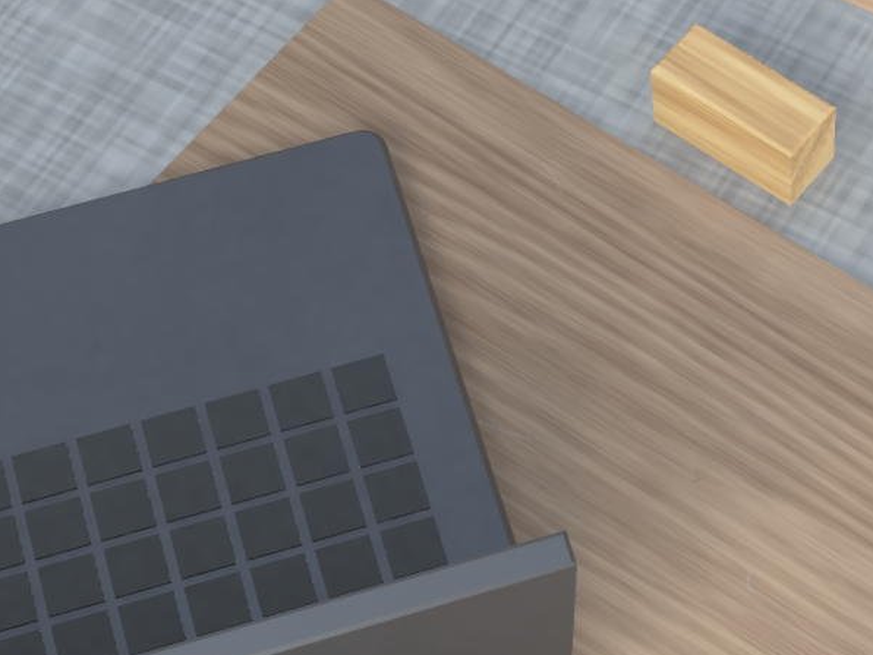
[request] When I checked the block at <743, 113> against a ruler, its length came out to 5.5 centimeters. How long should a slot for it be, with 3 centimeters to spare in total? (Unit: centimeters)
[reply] 8.5 centimeters
